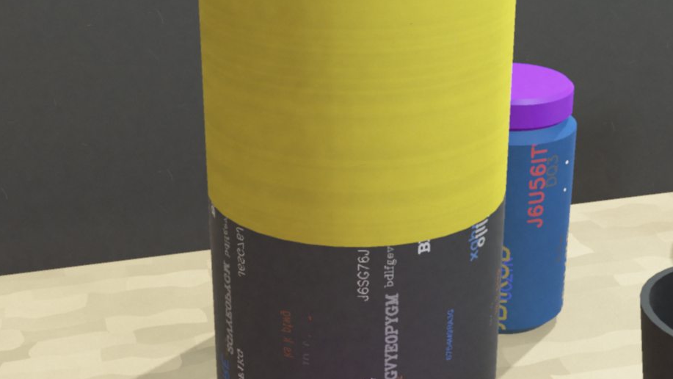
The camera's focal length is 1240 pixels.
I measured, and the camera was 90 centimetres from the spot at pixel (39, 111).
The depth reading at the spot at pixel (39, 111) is 90 centimetres.
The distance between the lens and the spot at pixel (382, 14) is 37.1 centimetres.
